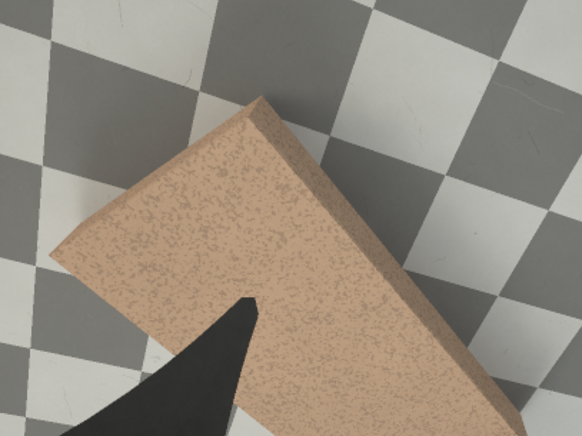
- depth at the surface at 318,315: 25.1 cm
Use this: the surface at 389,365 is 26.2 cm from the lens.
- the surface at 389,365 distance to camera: 26.2 cm
